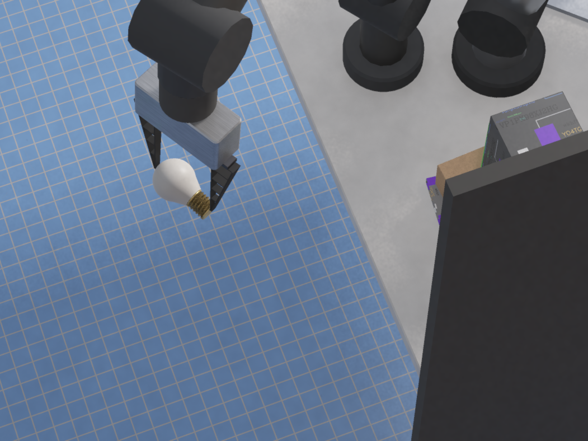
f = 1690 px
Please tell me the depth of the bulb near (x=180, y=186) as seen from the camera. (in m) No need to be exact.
about 2 metres
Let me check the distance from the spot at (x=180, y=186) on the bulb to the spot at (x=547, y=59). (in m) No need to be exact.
about 0.7 metres
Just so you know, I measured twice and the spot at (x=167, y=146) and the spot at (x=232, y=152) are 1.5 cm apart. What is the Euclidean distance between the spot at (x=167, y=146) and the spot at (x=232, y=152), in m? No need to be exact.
That 1.5 cm doesn't fit this picture. I'd estimate 1.5 metres.
